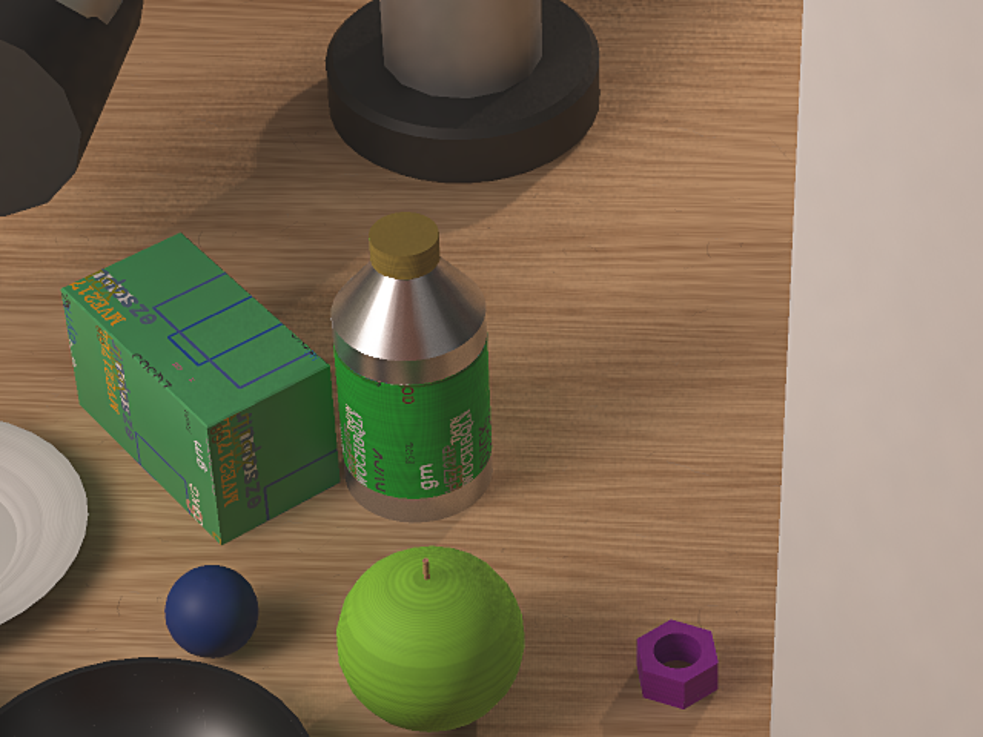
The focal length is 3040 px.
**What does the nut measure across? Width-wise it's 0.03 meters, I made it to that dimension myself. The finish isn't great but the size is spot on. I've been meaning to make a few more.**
0.03 meters

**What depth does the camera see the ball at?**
~1.14 meters

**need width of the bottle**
~0.06 meters

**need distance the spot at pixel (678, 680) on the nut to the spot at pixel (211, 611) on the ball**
~0.18 meters

